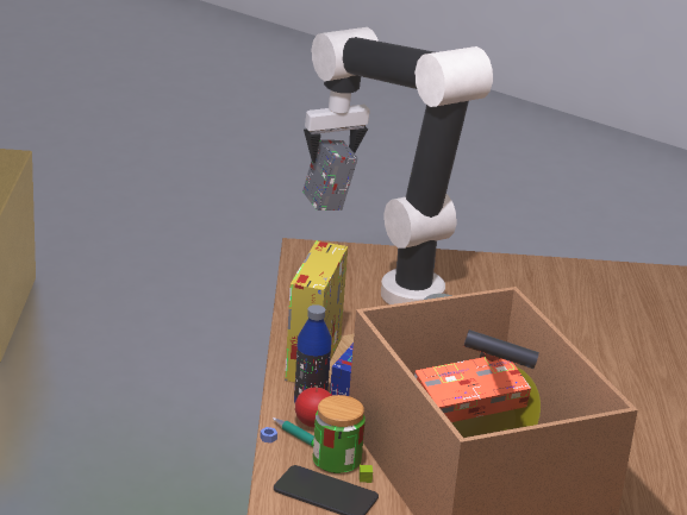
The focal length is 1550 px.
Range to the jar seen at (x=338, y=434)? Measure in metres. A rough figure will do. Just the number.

2.5

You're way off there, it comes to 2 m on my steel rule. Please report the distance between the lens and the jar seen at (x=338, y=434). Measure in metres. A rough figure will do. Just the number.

2

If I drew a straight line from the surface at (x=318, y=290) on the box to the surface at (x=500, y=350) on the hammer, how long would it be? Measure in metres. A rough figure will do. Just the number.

0.4

